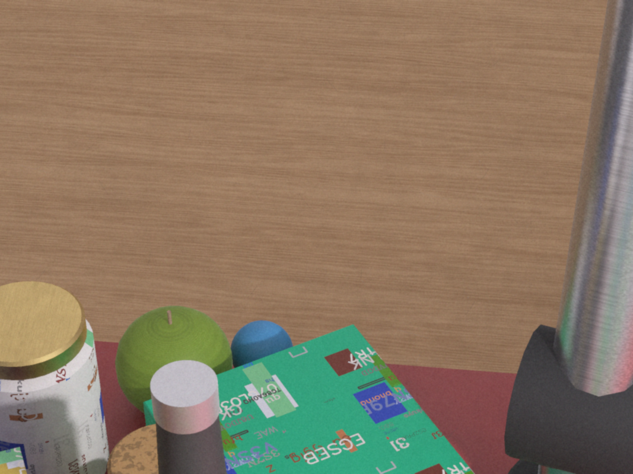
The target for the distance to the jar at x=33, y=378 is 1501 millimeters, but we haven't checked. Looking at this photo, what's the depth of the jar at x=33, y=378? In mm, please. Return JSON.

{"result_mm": 1094}

